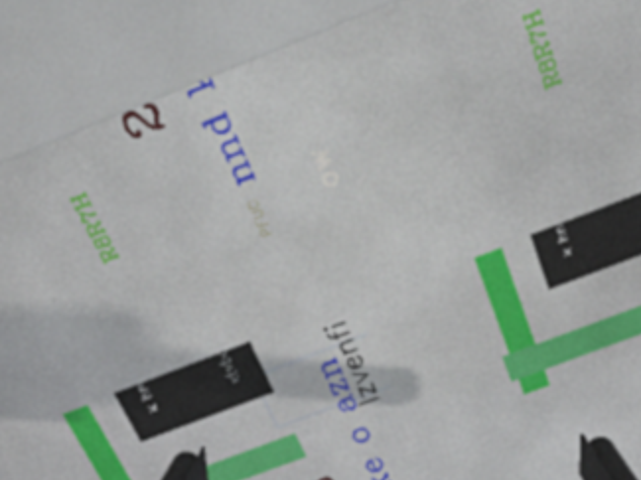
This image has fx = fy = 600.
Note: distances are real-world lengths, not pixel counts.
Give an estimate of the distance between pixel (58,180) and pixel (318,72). 0.061 m
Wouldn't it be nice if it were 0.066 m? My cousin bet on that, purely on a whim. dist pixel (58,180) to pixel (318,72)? 0.061 m
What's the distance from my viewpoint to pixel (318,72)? 0.125 m
